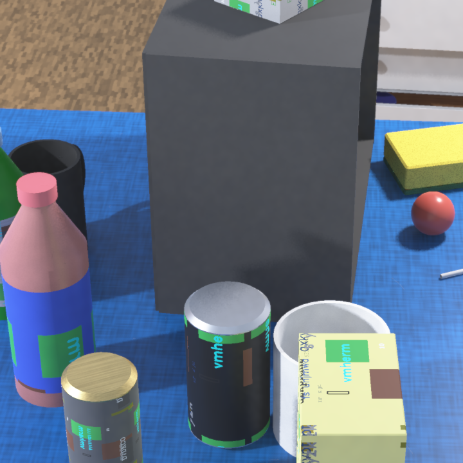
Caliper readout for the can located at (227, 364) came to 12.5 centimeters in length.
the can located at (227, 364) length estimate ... 12.5 centimeters
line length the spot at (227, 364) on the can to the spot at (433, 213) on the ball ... 33.5 centimeters
